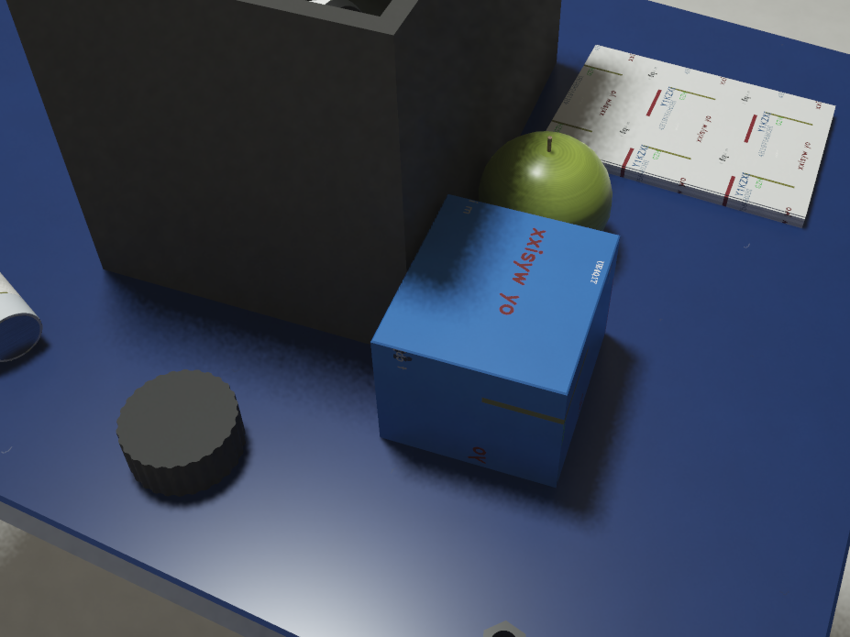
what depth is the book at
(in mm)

731 mm

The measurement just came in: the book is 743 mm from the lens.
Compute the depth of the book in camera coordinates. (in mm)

743 mm

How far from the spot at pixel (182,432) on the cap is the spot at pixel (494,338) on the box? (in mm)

169 mm

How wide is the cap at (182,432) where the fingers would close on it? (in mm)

59 mm

